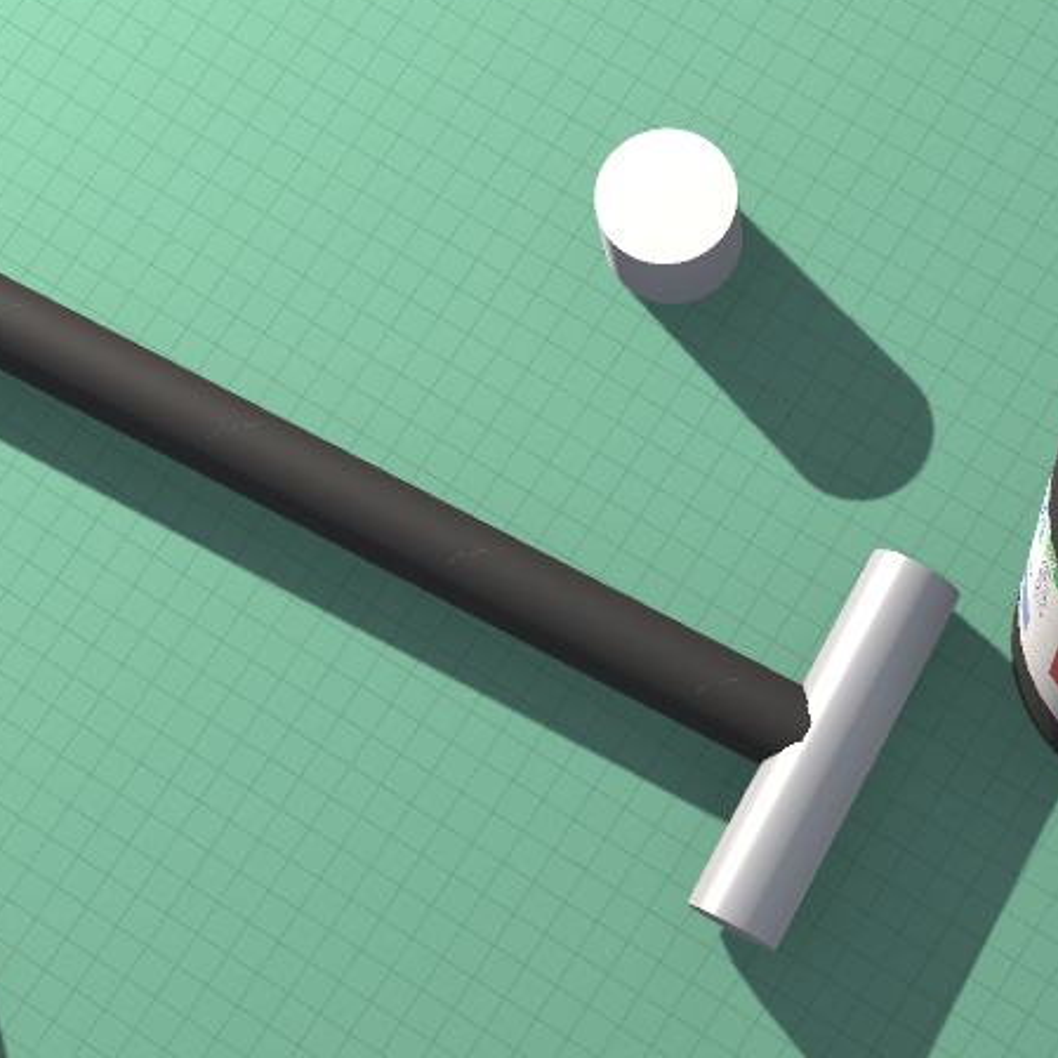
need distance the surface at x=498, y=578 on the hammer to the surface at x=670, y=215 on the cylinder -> A string stretched from the surface at x=498, y=578 on the hammer to the surface at x=670, y=215 on the cylinder would measure 112 mm.
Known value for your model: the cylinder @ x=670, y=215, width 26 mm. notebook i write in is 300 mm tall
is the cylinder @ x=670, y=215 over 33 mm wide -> no
